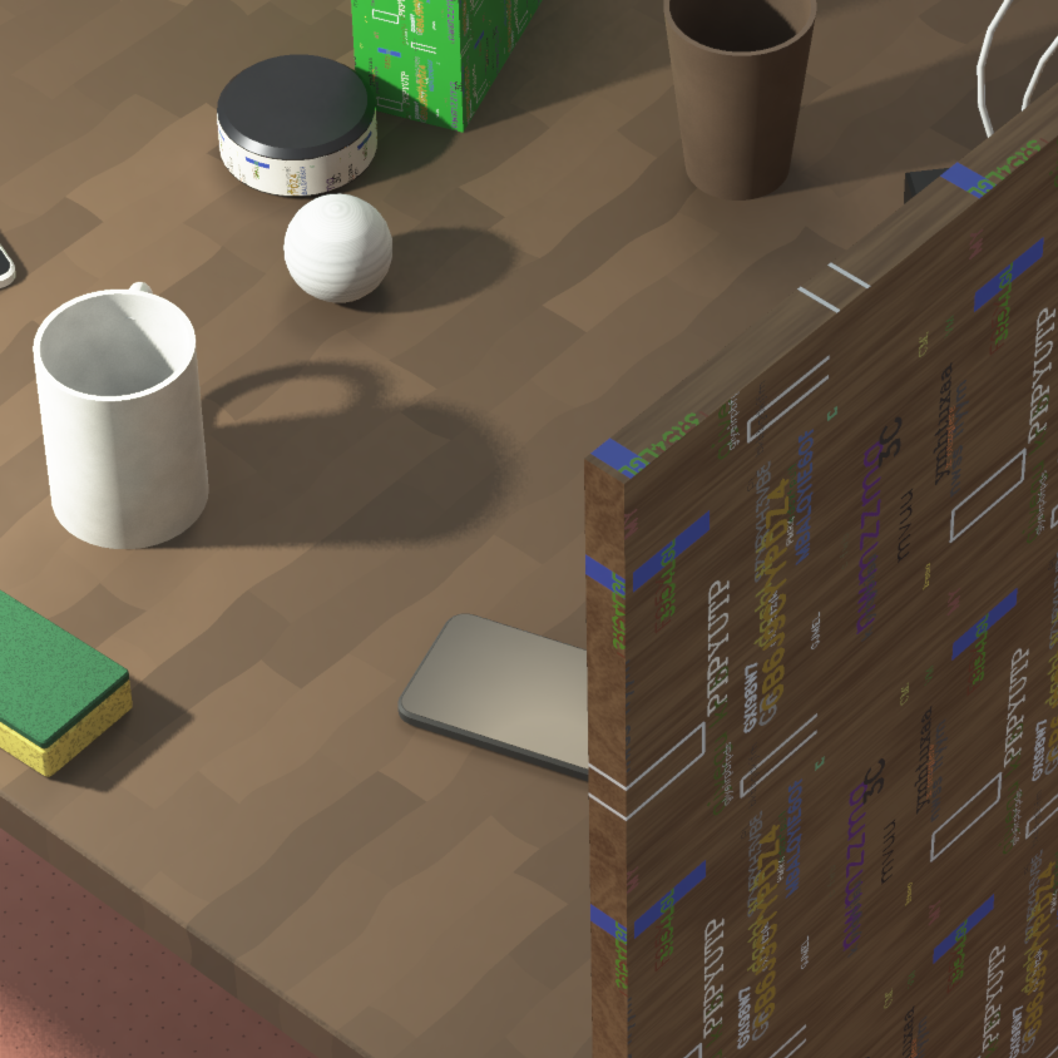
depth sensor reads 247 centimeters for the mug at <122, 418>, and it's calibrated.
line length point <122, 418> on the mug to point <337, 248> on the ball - 20 centimeters
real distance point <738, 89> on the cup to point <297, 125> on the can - 24 centimeters
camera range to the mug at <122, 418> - 247 centimeters
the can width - 8 centimeters
